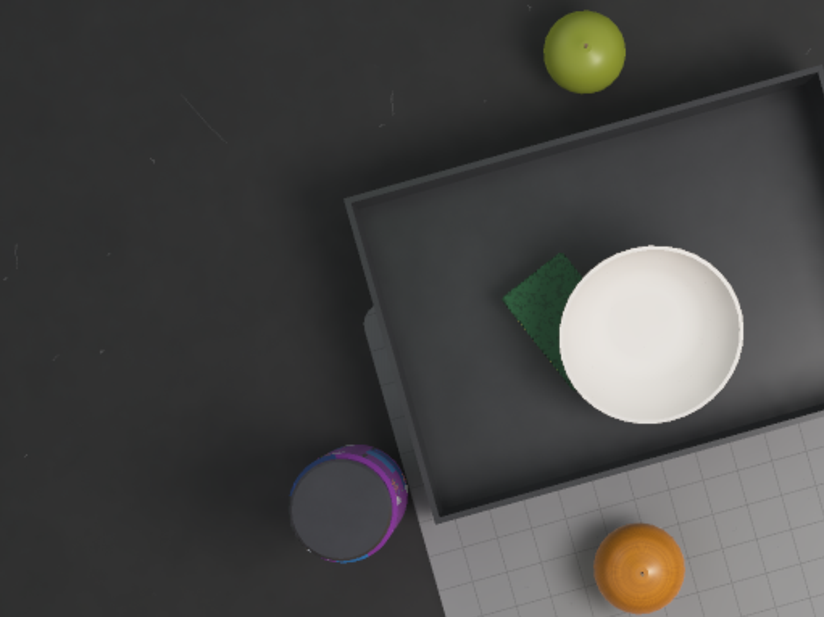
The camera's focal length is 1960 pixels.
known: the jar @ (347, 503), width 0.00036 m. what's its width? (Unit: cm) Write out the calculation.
0.00036 m can't be right, so I'll go by the picture.
Depth: about 143.0 cm
Edge pixels: (302, 472), (391, 531)
Size in pixels = sqrt((391 - 302)^2 + (531 - 472)^2) = 107 px
Physical size = depth * size in pixels / focal length = 143.0 * 107 / 1960 = 7.8 cm
